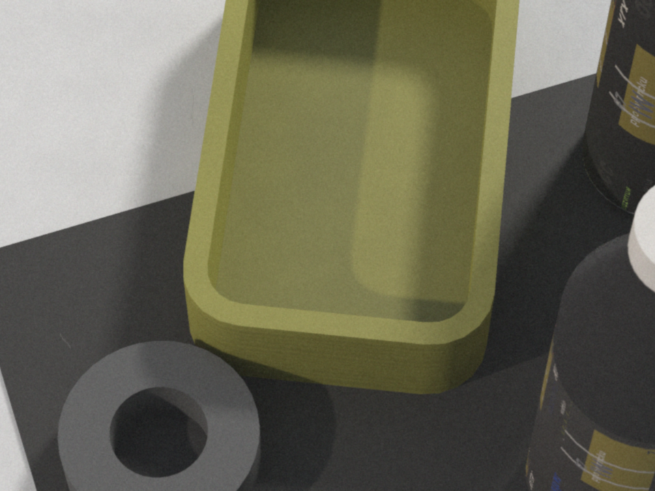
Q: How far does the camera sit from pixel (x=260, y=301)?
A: 29.9 inches
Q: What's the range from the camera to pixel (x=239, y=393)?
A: 28.6 inches
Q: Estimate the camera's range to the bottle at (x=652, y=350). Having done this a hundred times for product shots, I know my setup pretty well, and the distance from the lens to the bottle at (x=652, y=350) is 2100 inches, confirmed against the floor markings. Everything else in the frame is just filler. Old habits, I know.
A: I think there's been a mix-up: it looks like 23.2 inches, not 2100 inches.
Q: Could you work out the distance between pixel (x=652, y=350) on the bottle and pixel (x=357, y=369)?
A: 6.5 inches
